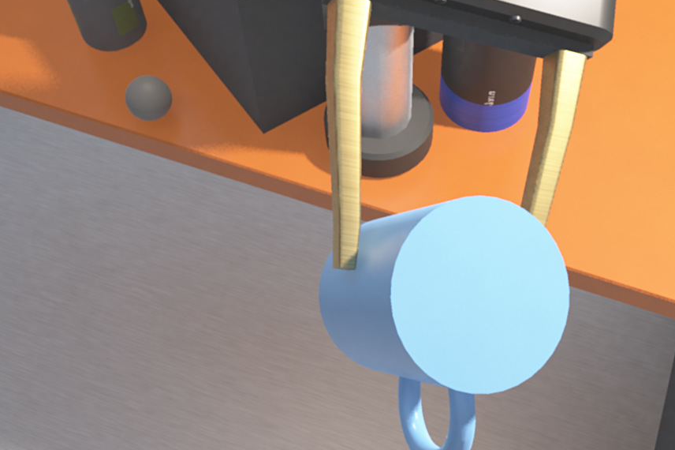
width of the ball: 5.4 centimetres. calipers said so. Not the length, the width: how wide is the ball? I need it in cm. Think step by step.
Real size ~ 5.4 cm (as stated)
Answer: 5.4 cm
